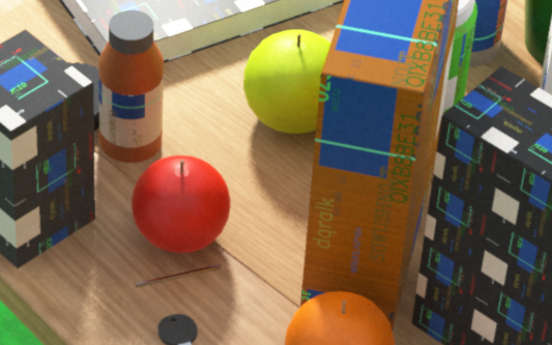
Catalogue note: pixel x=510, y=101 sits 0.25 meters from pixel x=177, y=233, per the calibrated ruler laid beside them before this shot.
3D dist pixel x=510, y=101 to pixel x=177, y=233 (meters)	0.25
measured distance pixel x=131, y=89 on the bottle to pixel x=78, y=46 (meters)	0.14
